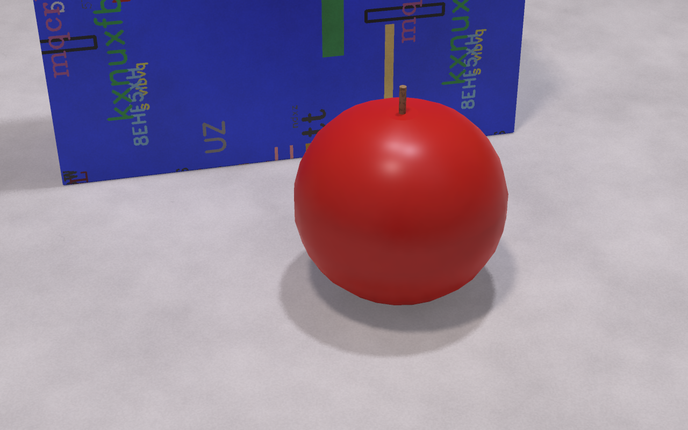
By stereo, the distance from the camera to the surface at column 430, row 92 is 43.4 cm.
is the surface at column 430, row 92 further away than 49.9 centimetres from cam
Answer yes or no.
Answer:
No.
